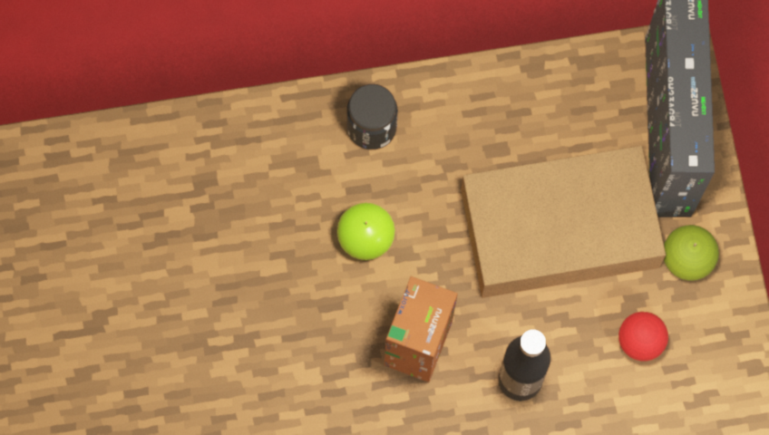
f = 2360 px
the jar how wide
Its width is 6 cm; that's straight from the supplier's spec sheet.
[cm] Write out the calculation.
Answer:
Real span ≈ 6.0 cm (your figure)
Answer: 6.0 cm
